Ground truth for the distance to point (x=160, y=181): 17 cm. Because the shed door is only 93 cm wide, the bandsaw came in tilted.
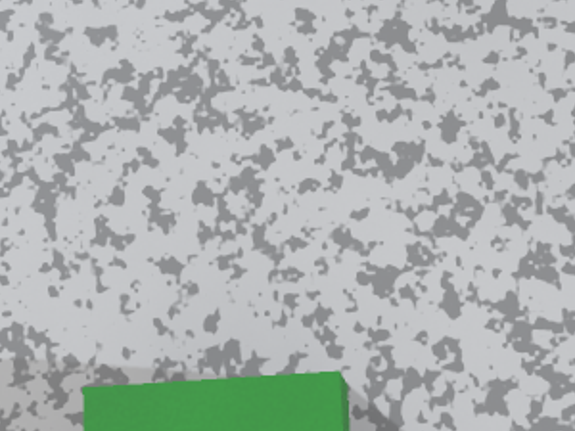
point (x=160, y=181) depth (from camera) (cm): 17
